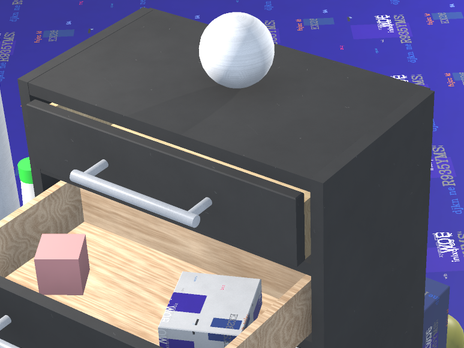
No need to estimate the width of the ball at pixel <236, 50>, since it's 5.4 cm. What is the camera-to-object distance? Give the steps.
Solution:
Real size = 5.4 cm (as stated)
Edge pixels: (210, 23), (263, 77)
Size in the image = sqrt((263 - 210)**2 + (77 - 23)**2) = 76 px
Focal length ~ 1350 px
Depth = focal length * real size / size in the image = 1350 * 5.4 / 76 = 95.9 cm
